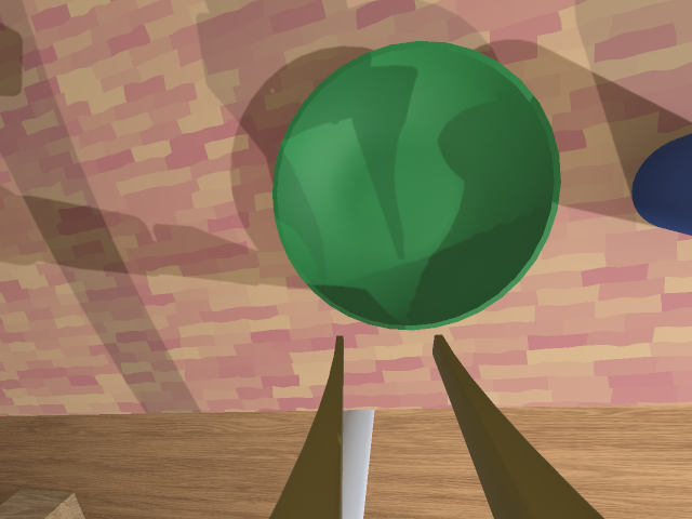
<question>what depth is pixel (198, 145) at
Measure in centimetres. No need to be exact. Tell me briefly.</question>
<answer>The camera is separated from pixel (198, 145) by 20cm.</answer>
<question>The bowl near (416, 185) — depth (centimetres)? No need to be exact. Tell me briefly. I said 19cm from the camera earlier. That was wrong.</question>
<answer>The depth of the bowl near (416, 185) is 17cm.</answer>
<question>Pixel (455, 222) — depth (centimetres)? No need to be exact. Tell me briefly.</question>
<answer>Pixel (455, 222) is at a depth of 17cm.</answer>
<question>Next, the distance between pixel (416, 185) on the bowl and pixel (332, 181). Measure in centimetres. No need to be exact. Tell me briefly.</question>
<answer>The Euclidean distance from pixel (416, 185) on the bowl to pixel (332, 181) measures 6cm.</answer>
